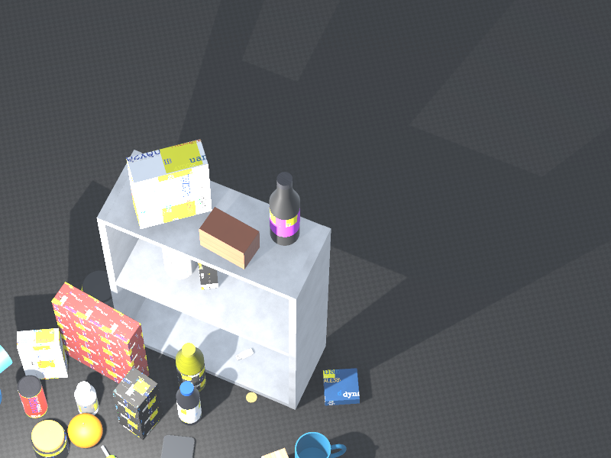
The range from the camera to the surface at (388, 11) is 4.9 metres.
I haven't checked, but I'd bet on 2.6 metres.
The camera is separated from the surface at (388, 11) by 4.9 metres.
